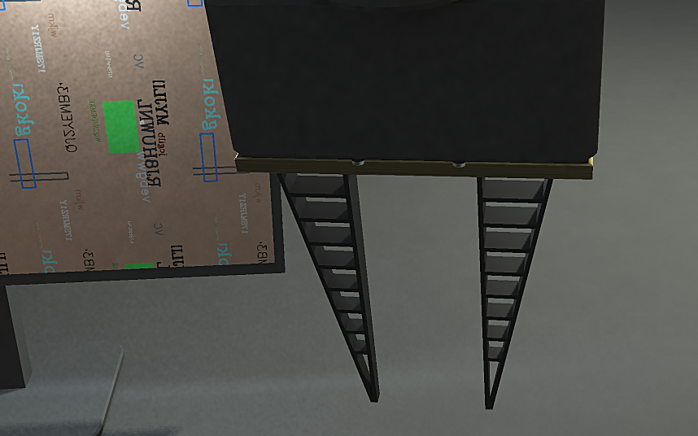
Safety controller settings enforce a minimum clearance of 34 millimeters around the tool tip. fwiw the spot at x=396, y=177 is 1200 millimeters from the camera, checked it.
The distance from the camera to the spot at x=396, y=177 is 1200 millimeters.
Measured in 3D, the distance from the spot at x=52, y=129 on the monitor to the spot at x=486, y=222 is 487 millimeters.
